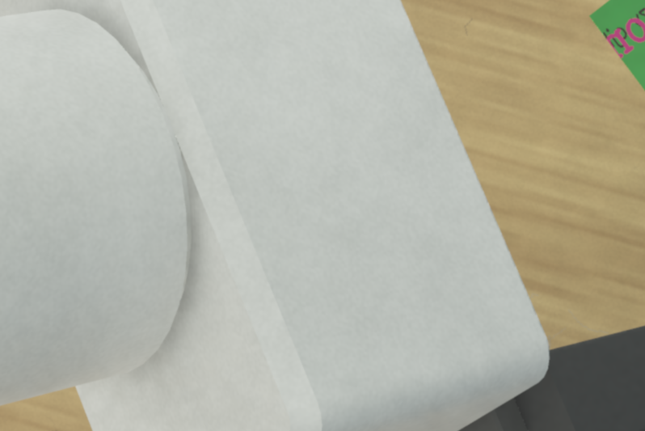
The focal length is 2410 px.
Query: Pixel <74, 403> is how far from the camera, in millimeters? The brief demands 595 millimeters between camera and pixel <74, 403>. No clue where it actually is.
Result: 618
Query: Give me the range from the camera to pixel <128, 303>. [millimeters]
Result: 362
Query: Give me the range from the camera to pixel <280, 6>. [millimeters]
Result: 384
